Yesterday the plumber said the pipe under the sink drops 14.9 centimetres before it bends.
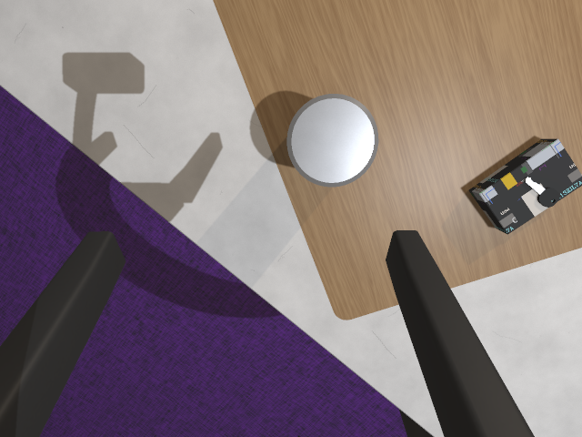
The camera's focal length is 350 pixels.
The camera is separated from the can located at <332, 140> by 28.2 centimetres.
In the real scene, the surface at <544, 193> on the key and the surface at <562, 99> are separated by 10.1 centimetres, point to point.
